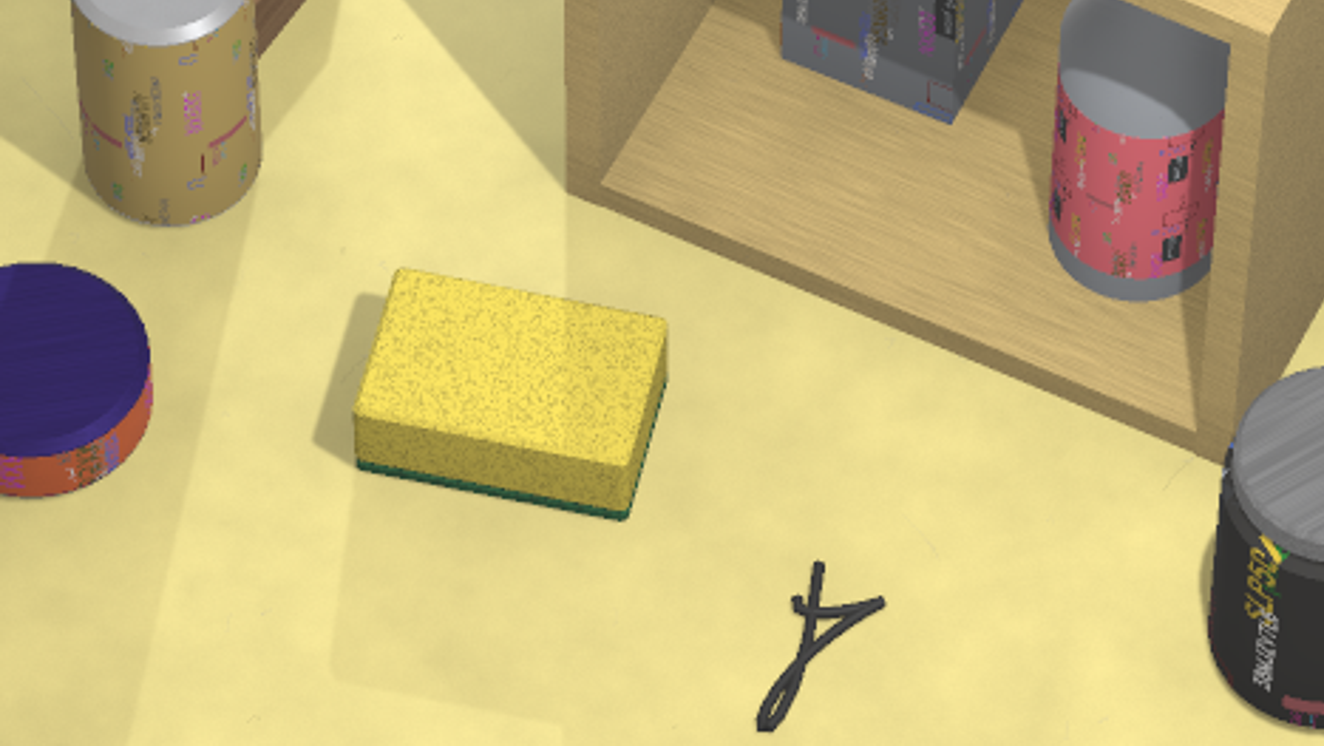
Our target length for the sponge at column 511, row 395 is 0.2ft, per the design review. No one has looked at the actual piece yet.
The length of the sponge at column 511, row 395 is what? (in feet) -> 0.3
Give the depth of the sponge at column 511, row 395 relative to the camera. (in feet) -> 11
